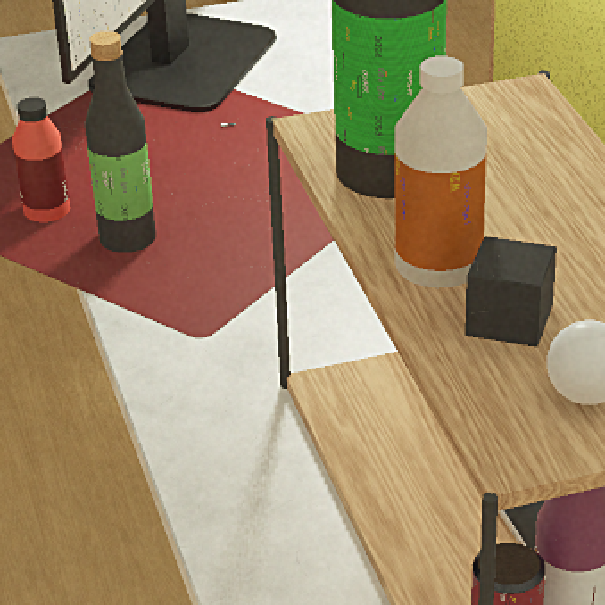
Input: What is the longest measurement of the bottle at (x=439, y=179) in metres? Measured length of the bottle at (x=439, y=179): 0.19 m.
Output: 0.19 m.
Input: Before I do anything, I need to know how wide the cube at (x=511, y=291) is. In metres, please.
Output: 0.07 m.
